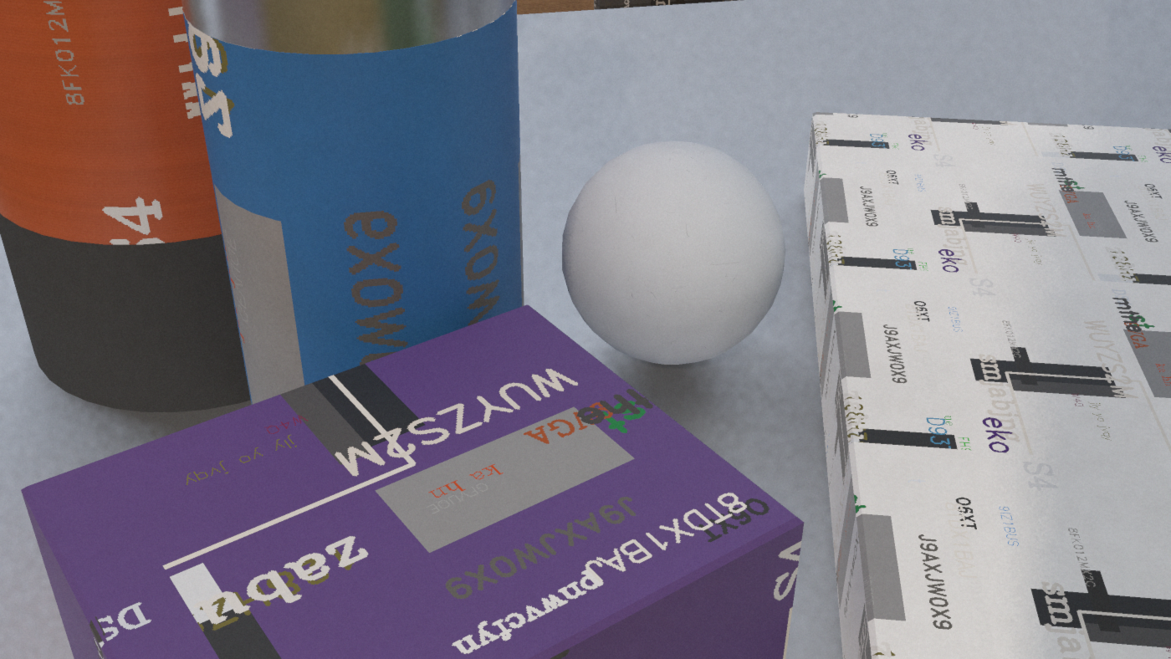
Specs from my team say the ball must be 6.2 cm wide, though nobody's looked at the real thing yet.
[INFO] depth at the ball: 24.4 cm
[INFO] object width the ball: 4.6 cm
